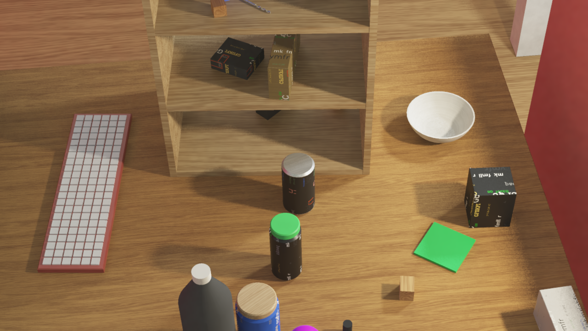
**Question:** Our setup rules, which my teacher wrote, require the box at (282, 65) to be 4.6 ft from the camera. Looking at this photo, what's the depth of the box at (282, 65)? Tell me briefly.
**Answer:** It's roughly 6.3 ft from the lens.

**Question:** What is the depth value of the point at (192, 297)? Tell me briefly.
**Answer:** The point at (192, 297) sits about 5.2 ft away.

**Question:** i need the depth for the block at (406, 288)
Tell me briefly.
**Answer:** Its depth is about 6.2 ft.

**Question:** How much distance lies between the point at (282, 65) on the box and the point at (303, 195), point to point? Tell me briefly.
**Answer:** It's about 0.9 ft.

